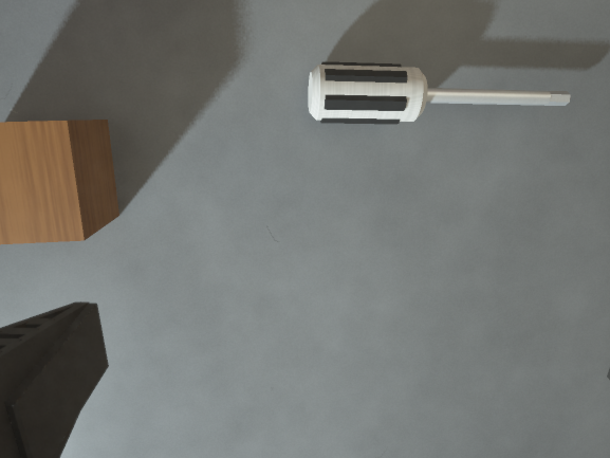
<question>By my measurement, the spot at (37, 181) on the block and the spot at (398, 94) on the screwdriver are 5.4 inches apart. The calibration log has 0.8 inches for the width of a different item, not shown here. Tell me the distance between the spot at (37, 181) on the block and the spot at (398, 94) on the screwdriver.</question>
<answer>5.4 inches</answer>
